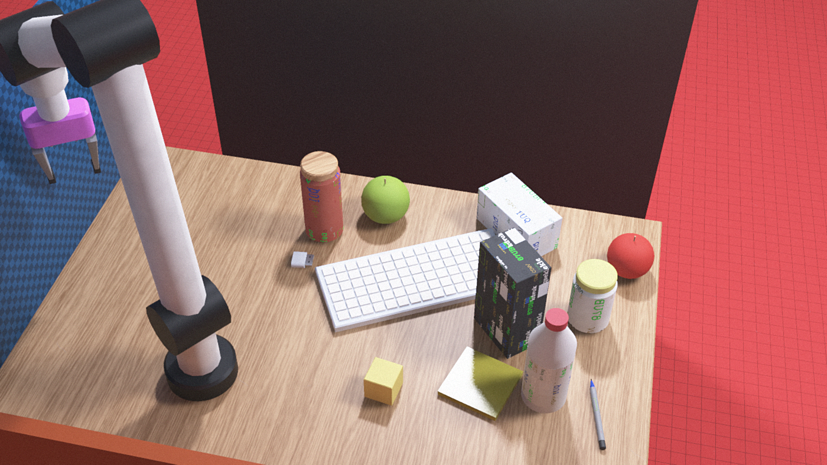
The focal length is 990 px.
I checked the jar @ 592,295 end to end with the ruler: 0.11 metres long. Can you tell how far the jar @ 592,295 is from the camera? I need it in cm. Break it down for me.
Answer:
Real span = 11.0 cm (given)
Endpoints: (584, 331), (600, 259)
Apparent span = √((600 − 584)² + (331 − 259)²) = 74 px
Distance = focal length × real span / apparent span = 990 × 11.0 / 74 = 147.2 cm
